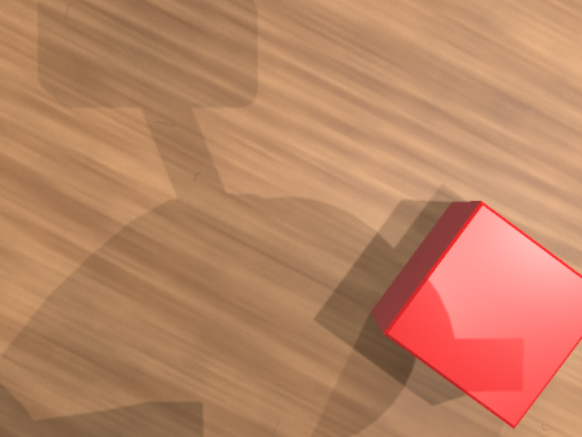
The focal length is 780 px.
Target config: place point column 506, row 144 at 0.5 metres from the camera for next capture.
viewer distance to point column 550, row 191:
0.36 metres
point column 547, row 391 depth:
0.37 metres
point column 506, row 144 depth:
0.36 metres
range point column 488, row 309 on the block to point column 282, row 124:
0.13 metres
